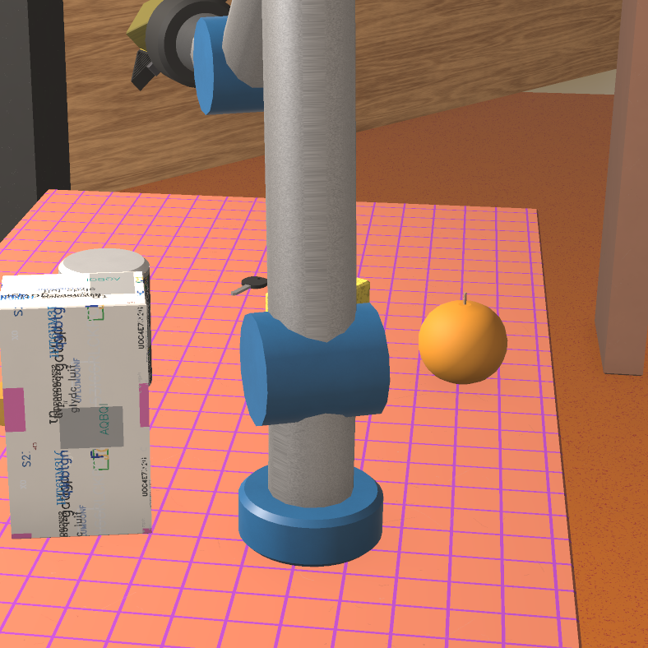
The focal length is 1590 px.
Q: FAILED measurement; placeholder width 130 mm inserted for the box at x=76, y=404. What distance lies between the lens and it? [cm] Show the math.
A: True span ≈ 9.5 cm
Edges: (4, 407), (148, 401)
Span in the image = √((148 − 4)² + (407 − 401)²) = 144 px
Distance = focal length × true span ÷ span in the image = 1590 × 9.5 ÷ 144 = 104.9 cm
